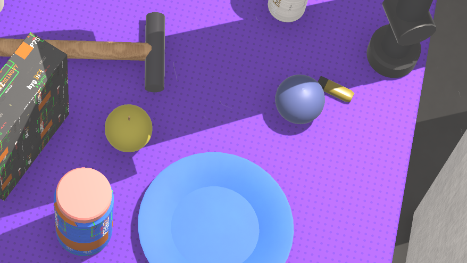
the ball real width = 0.2 feet.
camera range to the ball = 6.1 feet.
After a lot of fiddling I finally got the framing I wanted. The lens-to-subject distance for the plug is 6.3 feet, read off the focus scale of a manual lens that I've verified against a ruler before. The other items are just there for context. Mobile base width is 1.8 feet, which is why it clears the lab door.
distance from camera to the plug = 6.3 feet.
